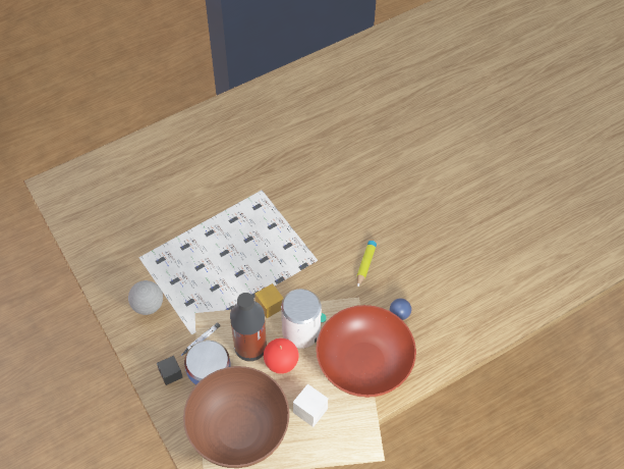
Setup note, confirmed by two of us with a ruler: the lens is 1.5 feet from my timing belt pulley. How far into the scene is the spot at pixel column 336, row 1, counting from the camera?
9.7 feet
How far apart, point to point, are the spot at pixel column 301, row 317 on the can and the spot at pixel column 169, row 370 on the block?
0.9 feet
